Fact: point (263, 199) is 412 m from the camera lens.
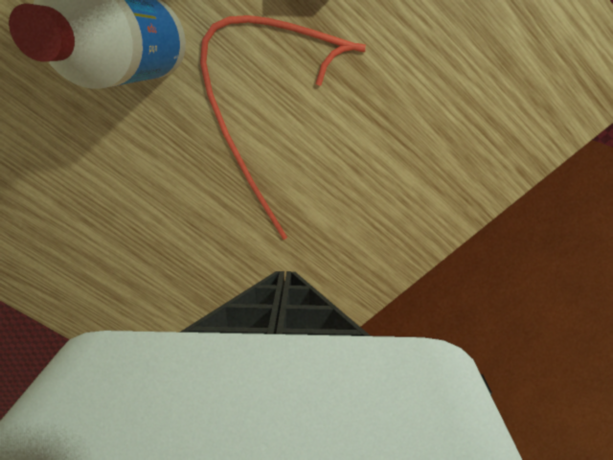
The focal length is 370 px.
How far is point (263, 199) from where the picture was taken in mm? Roughly 412 mm. The 412 m figure must have the wrong number or unit.
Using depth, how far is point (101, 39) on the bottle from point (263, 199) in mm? 213 mm.
